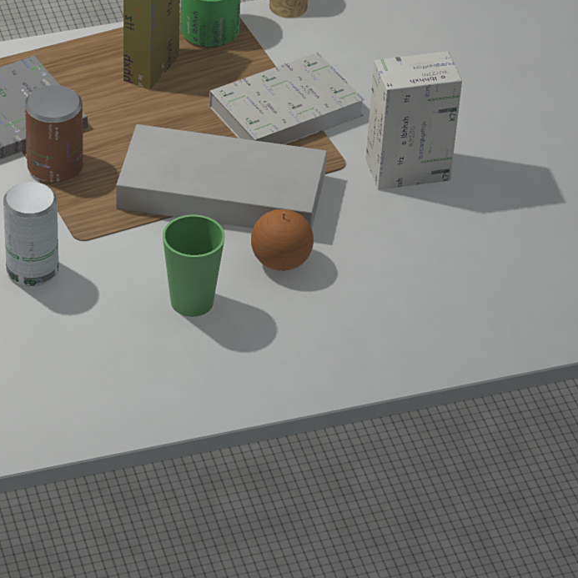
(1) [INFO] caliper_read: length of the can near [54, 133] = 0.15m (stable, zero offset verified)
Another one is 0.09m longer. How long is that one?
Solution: 0.24m
